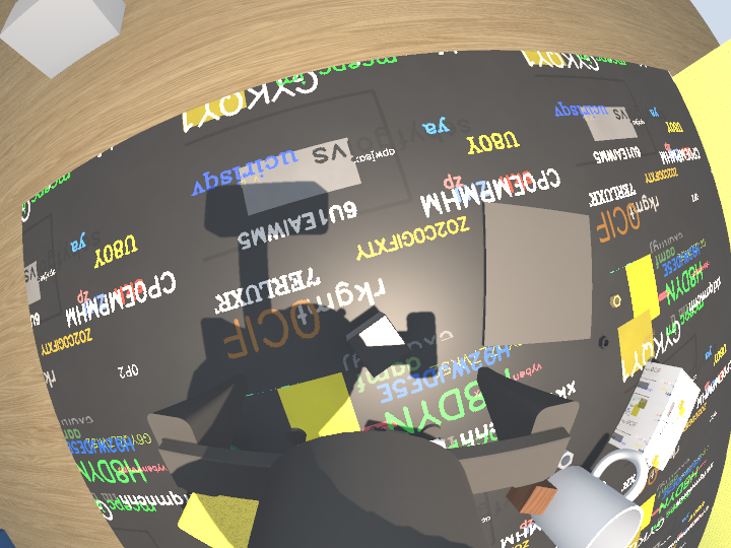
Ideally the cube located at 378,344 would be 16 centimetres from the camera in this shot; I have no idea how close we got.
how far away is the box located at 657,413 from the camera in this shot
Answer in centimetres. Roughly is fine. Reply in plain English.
Along the camera's viewing axis, the box located at 657,413 is 18 centimetres out.
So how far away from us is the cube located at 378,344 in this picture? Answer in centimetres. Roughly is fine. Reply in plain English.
The camera sees the cube located at 378,344 at a depth of 18 centimetres.
